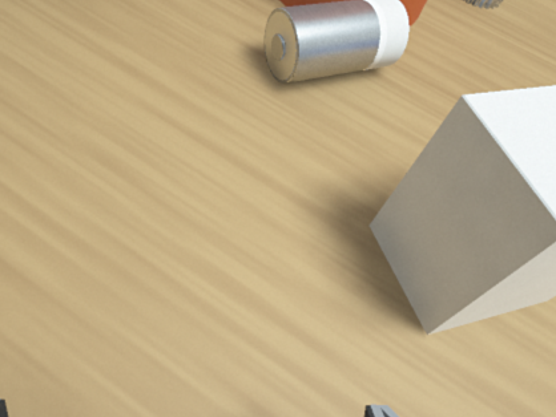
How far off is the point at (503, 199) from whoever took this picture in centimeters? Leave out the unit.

10.7

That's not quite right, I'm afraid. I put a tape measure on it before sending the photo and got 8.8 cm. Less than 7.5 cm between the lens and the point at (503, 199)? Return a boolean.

false

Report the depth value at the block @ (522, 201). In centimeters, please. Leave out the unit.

8.5

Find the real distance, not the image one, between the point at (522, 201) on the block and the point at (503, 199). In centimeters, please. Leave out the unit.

0.4

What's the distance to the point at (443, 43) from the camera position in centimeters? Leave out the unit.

19.2

